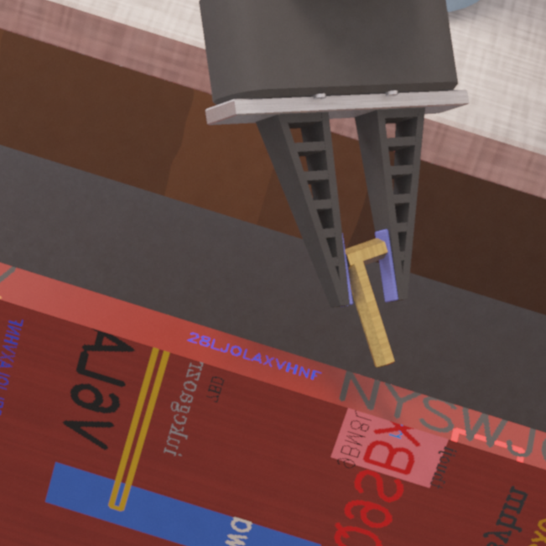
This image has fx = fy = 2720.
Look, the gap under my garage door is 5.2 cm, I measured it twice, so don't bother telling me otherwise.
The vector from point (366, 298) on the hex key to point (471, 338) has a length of 127.2 cm.
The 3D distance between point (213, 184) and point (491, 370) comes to 28.3 cm.
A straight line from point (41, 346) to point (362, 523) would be 14.4 cm long.
